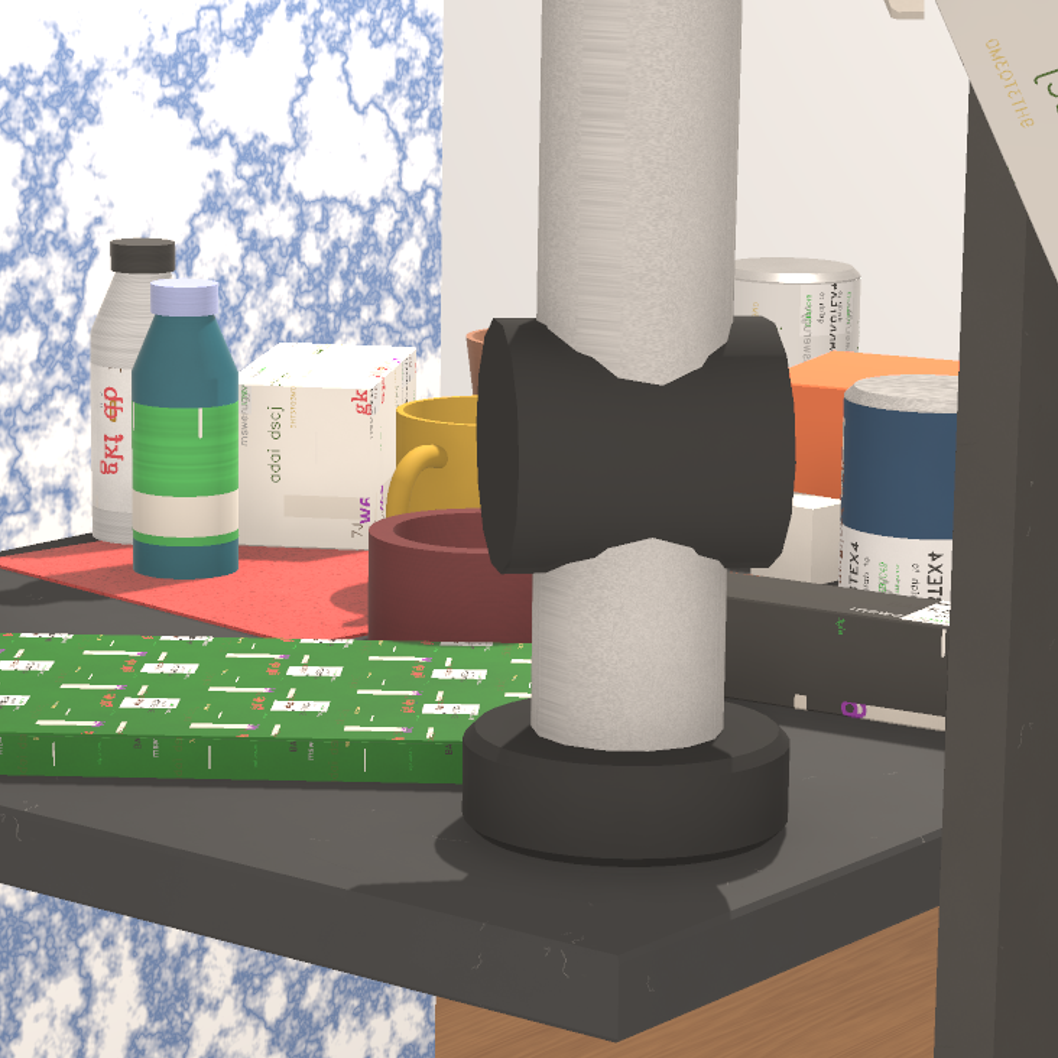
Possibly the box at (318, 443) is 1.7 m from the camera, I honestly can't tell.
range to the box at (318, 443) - 1.8 m
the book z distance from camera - 1.4 m
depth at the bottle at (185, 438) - 1.7 m
